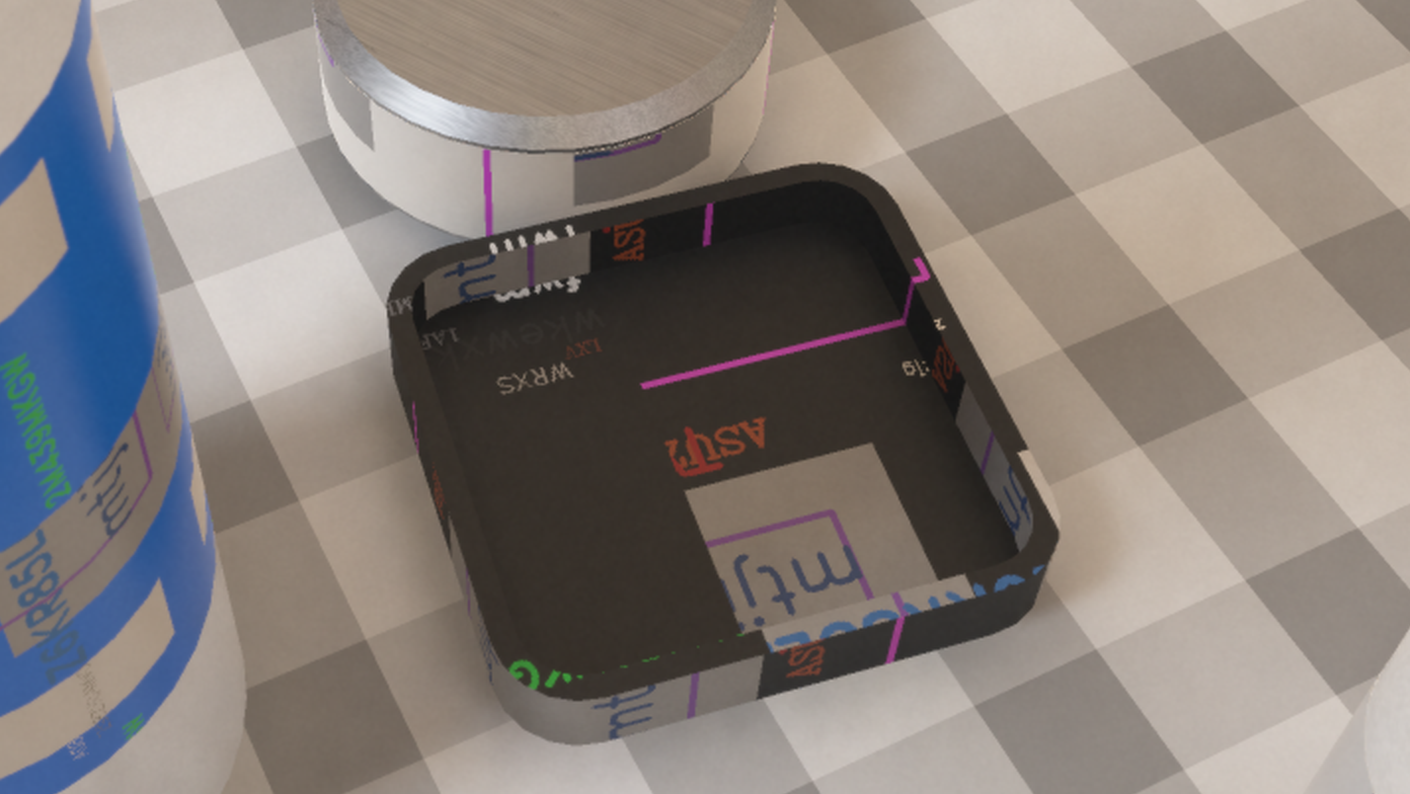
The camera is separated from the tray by 35.5 centimetres.
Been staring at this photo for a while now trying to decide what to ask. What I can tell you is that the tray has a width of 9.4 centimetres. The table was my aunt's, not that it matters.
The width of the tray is 9.4 centimetres.
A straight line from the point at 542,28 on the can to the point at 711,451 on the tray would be 8 centimetres long.
